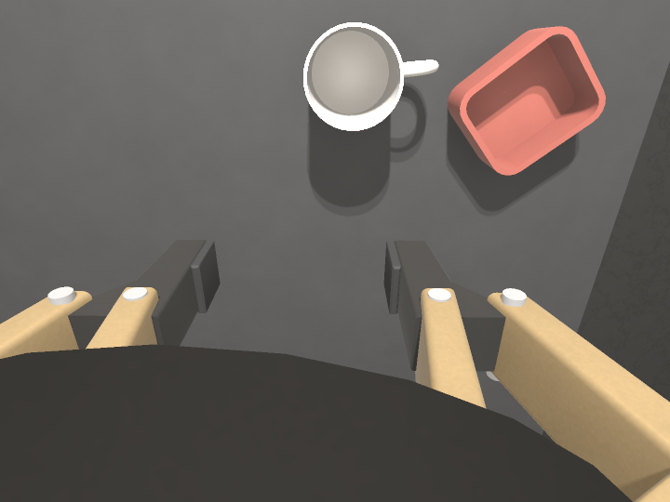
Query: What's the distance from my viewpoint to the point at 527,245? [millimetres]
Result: 524
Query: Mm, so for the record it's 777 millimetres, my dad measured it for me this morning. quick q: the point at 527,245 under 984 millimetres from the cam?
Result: Yes.
